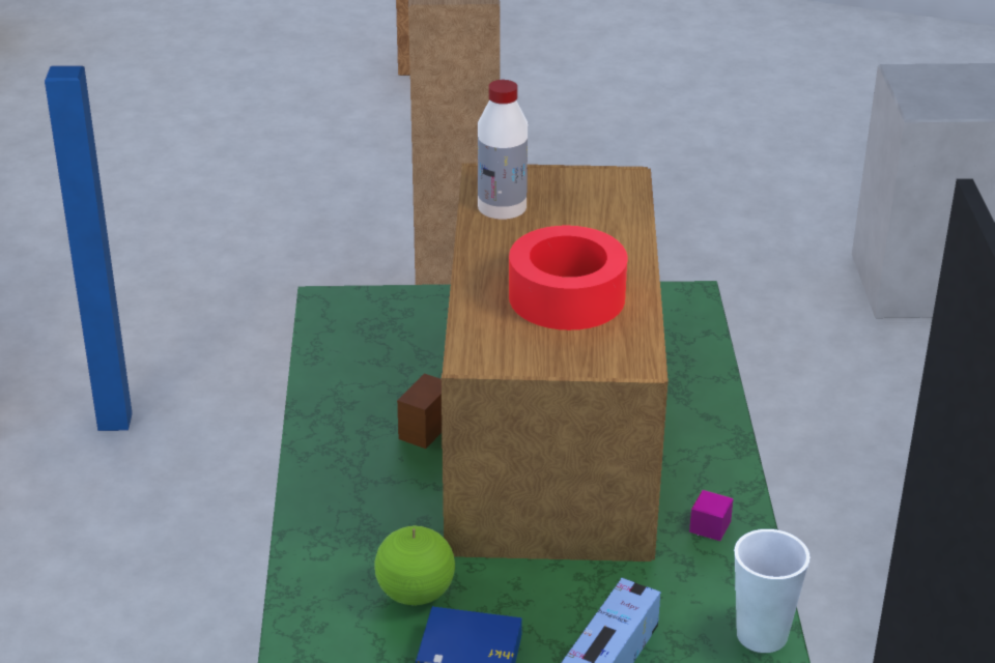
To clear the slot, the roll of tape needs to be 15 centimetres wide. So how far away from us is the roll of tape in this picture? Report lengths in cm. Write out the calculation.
Real span ≈ 11.2 cm
Edges: (509, 278), (625, 278)
Apparent span = 625 - 509 = 116 px
Focal length ≈ 1800 px
Distance from the camera = focal length * real span / apparent span = 1800 * 11.2 / 116 = 173.8 cm
